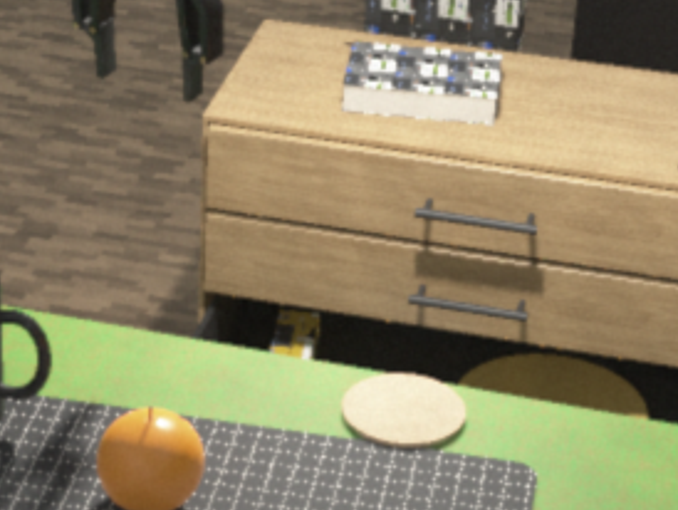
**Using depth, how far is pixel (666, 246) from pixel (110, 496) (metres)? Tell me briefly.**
Straight-line distance, pixel (666, 246) to pixel (110, 496): 1.1 m.

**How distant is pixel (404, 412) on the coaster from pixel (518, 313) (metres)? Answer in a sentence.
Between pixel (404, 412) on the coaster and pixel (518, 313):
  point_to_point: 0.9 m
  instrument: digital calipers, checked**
Pixel (404, 412) on the coaster and pixel (518, 313) are 0.9 m apart.

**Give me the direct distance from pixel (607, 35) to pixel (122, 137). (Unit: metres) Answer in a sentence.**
The segment joining pixel (607, 35) and pixel (122, 137) has a length of 0.8 m.

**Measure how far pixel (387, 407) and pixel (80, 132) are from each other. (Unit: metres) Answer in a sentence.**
From pixel (387, 407) to pixel (80, 132) it is 2.1 m.

